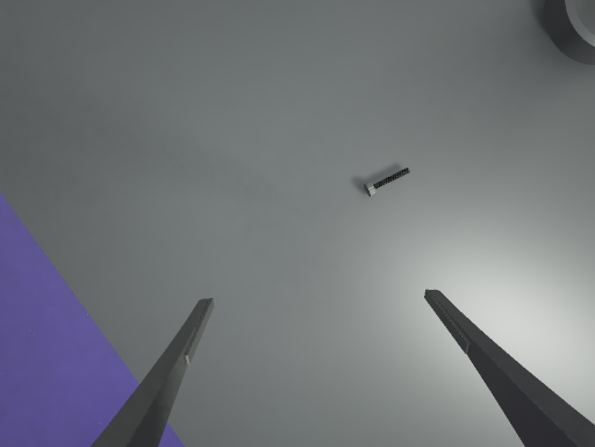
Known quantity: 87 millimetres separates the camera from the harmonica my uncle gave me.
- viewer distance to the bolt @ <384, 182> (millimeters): 217
